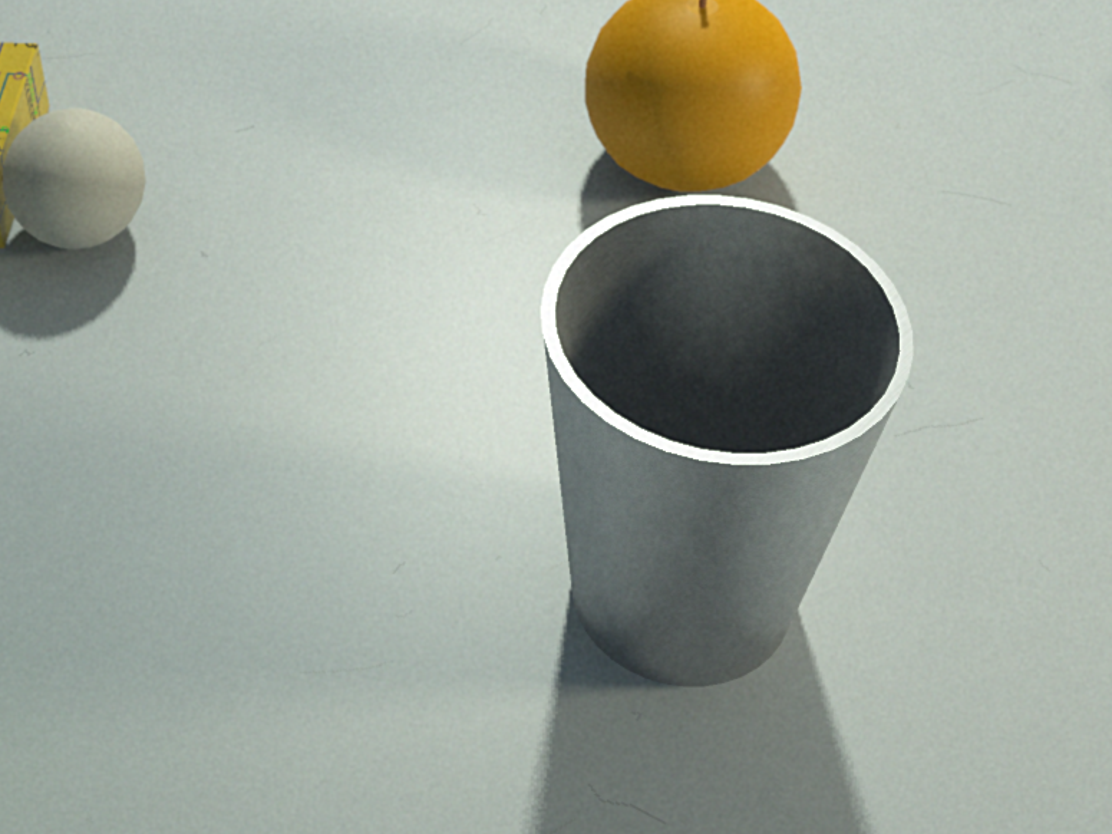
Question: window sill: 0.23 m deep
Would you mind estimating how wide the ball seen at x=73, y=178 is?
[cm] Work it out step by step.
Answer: Depth ≈ 56.1 cm
Edges: (3, 178), (145, 178)
Apparent size = 145 - 3 = 142 px
Focal length ≈ 1780 px
True size = depth · apparent size / focal length = 56.1 · 142 / 1780 = 4.5 cm
